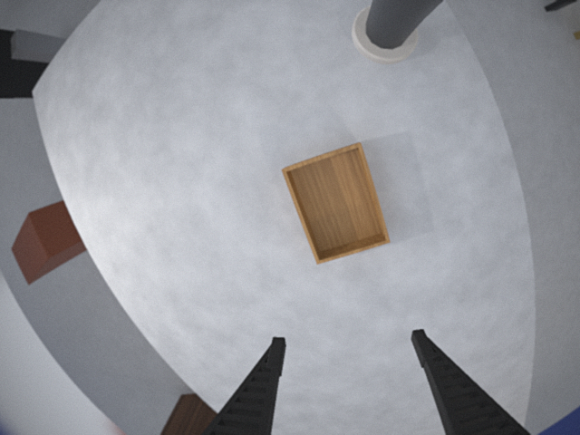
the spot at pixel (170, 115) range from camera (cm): 37.7
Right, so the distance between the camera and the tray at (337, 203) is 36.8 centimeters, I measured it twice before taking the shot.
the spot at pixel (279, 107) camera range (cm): 34.6
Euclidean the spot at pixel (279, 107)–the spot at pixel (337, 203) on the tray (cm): 15.5
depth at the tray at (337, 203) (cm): 36.8
